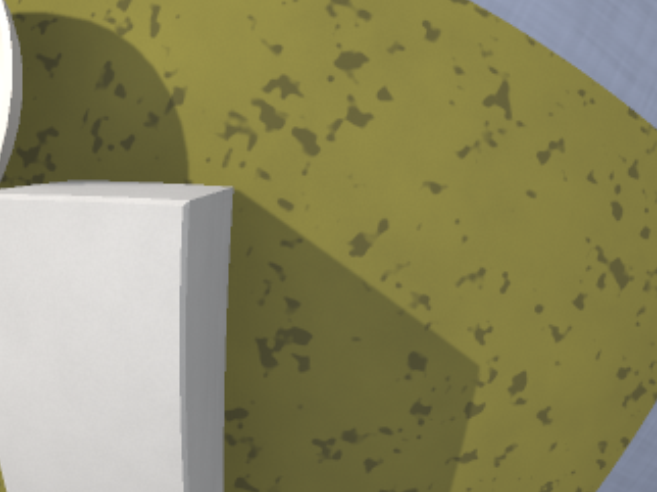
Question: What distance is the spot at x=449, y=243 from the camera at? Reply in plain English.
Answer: Along the camera's viewing axis, the spot at x=449, y=243 is 0.174m out.

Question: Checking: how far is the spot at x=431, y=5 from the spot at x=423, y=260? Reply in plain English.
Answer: A string stretched from the spot at x=431, y=5 to the spot at x=423, y=260 would measure 0.091m.

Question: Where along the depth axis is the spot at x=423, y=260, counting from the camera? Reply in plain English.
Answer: Measured from the camera, the spot at x=423, y=260 is 0.174m away.

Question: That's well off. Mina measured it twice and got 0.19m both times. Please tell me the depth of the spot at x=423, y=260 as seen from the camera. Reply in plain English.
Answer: The distance from the camera to the spot at x=423, y=260 is 0.19m.

